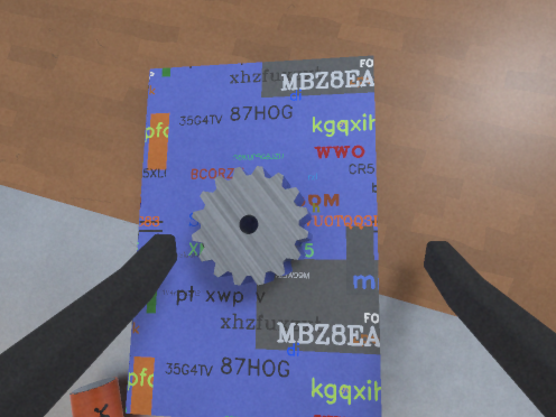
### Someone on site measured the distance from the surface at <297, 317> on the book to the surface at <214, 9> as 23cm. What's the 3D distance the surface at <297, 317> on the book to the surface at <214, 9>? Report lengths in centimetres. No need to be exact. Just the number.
23

